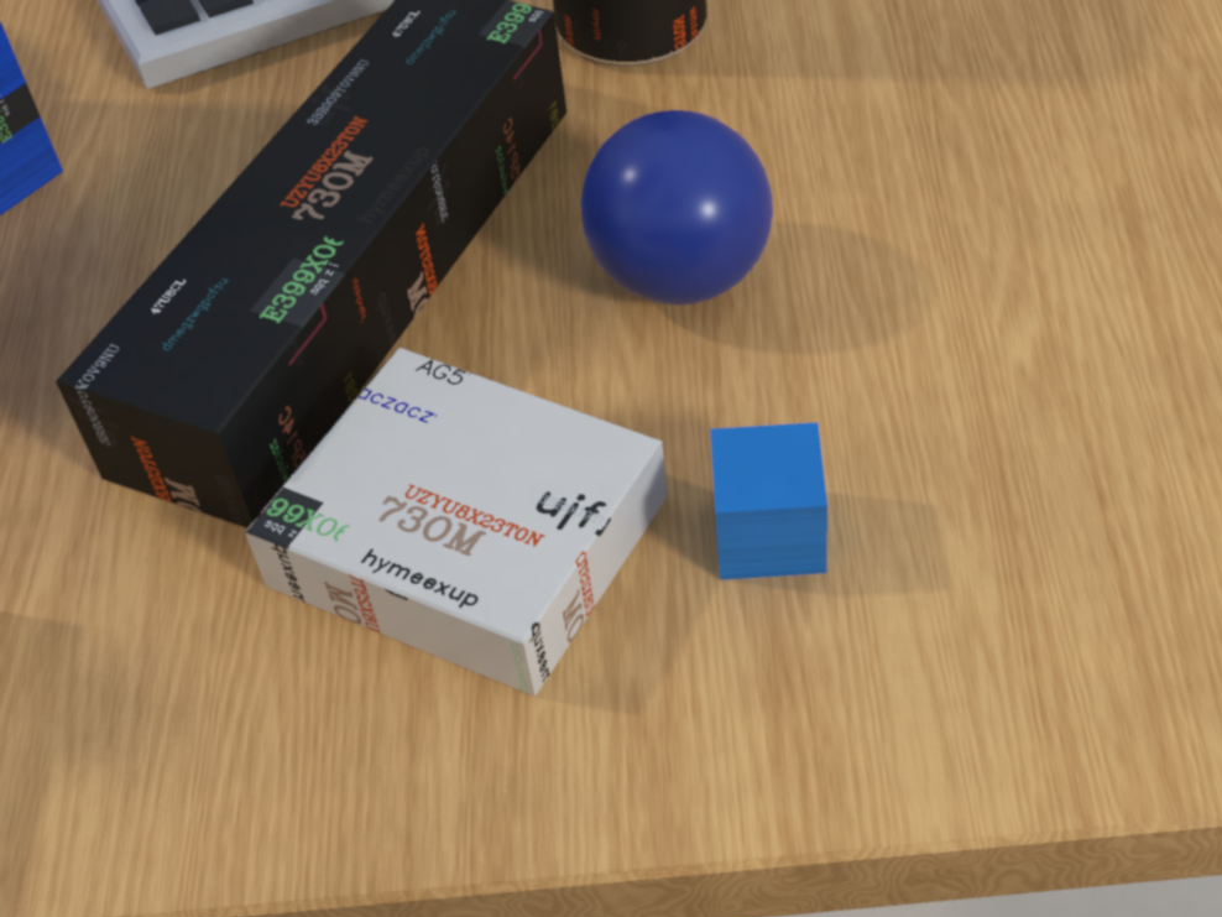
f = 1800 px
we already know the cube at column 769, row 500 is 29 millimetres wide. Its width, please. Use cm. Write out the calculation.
True size ≈ 2.9 cm (from the question)
Answer: 2.9 cm
